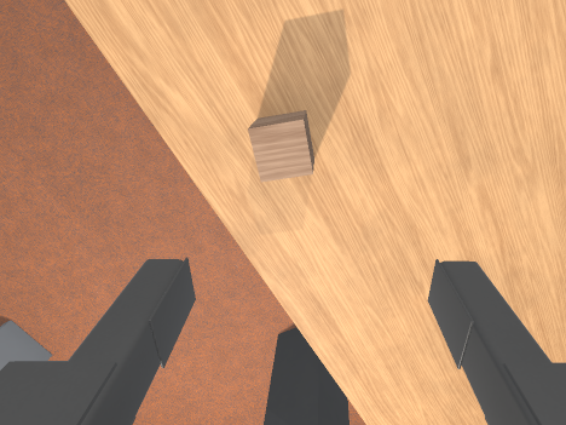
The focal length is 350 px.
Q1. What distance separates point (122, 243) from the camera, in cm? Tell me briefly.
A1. I'd estimate 141.6 centimetres.

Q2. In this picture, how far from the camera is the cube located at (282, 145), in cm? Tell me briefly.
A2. Approximately 28.3 centimetres.

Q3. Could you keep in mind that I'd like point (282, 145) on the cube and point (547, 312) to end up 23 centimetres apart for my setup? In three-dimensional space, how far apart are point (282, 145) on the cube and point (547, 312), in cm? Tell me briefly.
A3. Looks like 35.9 centimetres.

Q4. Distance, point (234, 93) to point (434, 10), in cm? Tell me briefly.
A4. Somewhere around 17.3 centimetres.

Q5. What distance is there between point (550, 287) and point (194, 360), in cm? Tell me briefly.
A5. Just about 159.4 centimetres.

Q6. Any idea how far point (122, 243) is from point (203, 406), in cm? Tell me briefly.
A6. It's about 96.5 centimetres.

